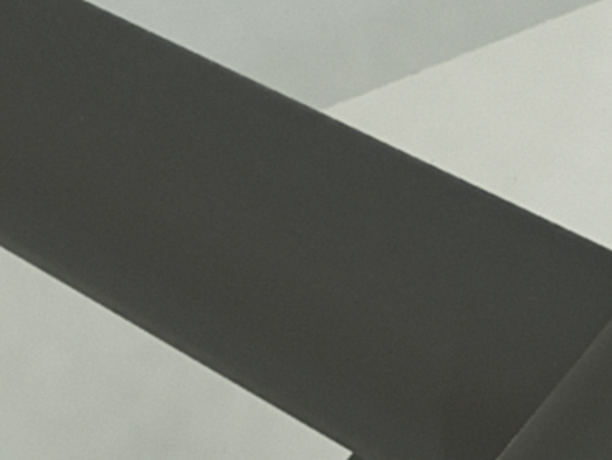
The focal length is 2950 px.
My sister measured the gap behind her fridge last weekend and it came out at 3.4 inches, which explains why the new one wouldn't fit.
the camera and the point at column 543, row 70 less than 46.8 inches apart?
yep
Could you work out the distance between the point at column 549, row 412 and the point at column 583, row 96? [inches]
The distance from the point at column 549, row 412 to the point at column 583, row 96 is 17.8 inches.
